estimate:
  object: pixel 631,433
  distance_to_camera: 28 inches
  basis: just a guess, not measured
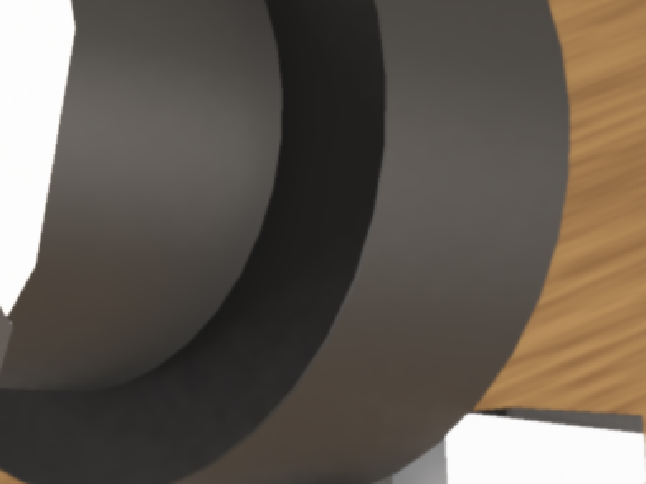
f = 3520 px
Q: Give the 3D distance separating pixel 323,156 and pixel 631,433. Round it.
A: The segment joining pixel 323,156 and pixel 631,433 has a length of 3 inches.
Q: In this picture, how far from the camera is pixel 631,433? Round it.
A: Measured from the camera, pixel 631,433 is 16 inches away.
